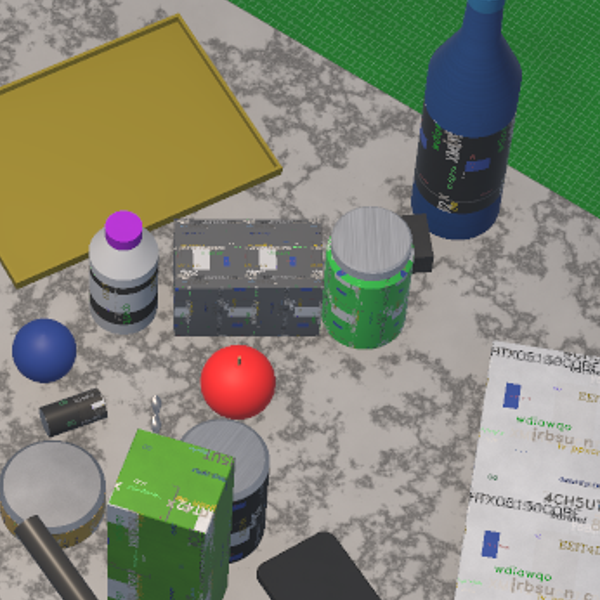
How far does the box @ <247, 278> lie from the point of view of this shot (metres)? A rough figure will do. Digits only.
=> 2.7
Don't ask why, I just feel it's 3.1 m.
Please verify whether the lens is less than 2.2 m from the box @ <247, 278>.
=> no
